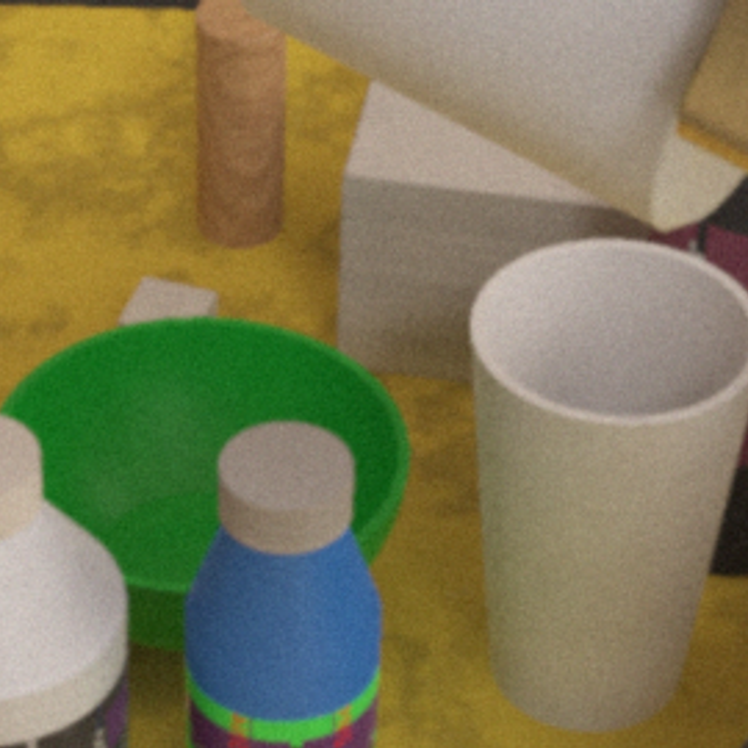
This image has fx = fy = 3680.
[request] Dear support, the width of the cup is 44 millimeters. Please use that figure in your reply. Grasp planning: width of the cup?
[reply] 44 millimeters
